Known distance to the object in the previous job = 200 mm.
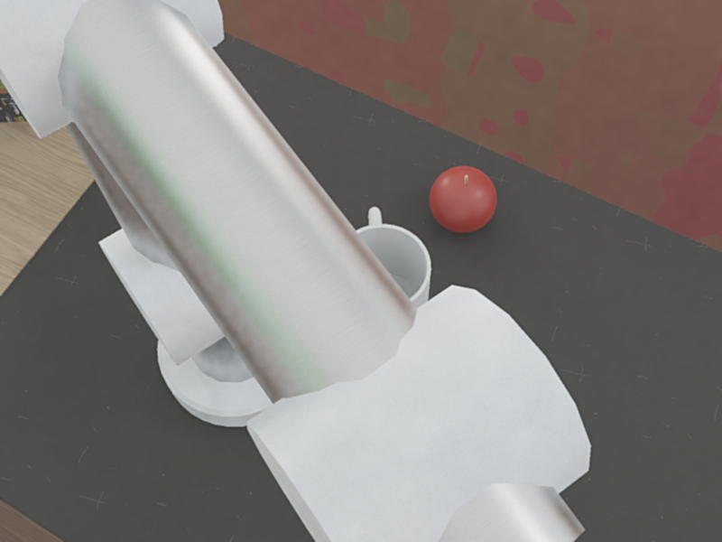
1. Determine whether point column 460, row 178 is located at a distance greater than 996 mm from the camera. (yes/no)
No.
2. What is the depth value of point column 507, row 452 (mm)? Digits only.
354
